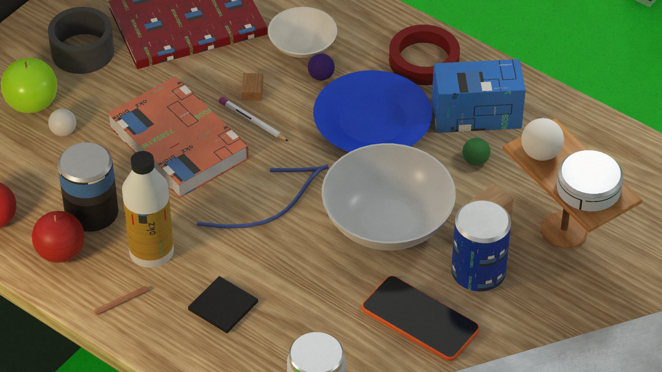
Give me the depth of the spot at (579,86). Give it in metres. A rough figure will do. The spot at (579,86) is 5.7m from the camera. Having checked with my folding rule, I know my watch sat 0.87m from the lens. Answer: 5.7m
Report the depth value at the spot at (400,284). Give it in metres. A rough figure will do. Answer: 3.6m
